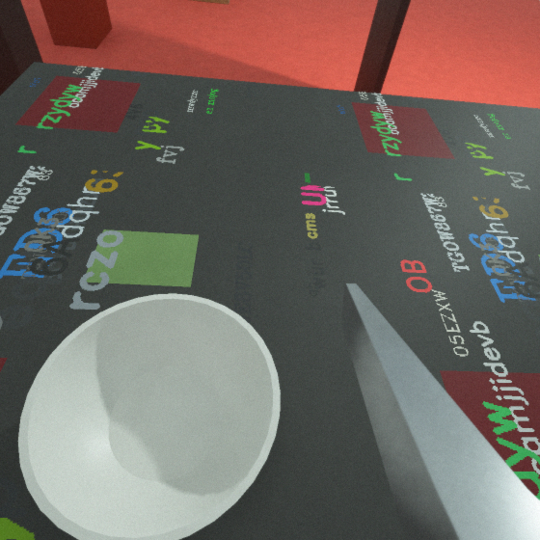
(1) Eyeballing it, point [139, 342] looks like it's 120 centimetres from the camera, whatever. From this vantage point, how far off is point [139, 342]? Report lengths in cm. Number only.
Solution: 17.9
